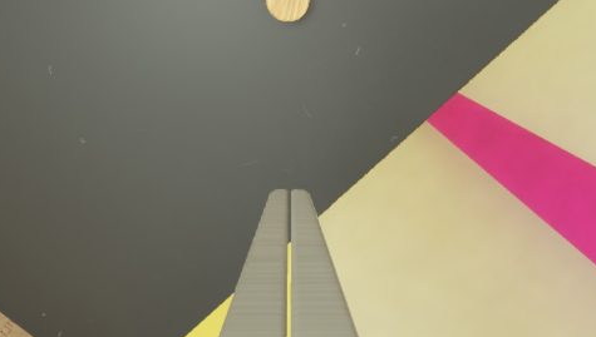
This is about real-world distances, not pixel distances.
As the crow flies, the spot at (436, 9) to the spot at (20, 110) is 13 inches.
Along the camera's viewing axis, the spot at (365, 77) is 15 inches out.
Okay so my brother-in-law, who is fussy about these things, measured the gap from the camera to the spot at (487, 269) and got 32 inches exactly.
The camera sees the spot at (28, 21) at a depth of 16 inches.
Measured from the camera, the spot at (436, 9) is 16 inches away.
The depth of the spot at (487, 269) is 32 inches.
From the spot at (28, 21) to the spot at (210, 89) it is 6 inches.
